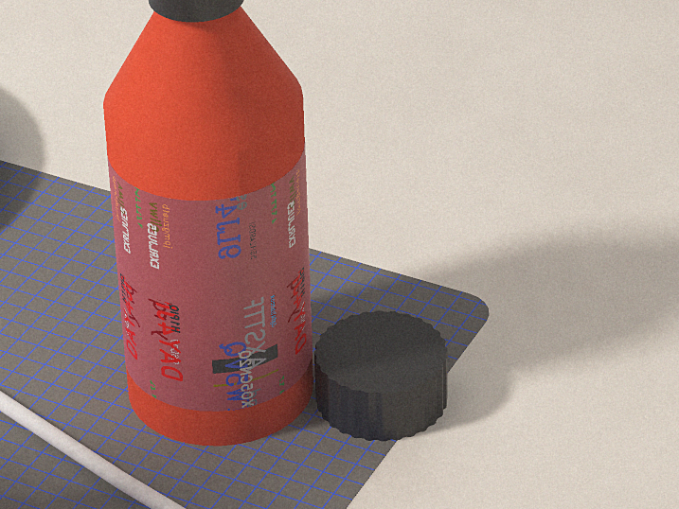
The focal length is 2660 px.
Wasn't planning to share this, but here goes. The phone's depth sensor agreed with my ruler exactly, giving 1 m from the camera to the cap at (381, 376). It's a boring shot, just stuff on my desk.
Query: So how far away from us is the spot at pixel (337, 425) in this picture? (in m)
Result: 1.011 m
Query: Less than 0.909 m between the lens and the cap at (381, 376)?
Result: no
